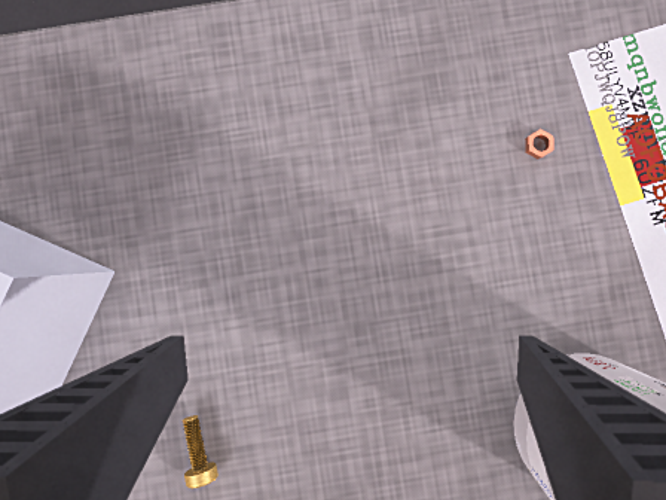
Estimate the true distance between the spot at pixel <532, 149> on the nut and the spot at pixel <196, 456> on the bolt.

6.7 in.

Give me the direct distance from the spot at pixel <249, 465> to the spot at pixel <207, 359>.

1.7 in.

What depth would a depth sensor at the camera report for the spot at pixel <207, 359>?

8.5 in.

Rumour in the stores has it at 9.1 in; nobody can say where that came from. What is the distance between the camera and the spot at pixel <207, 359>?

8.5 in.

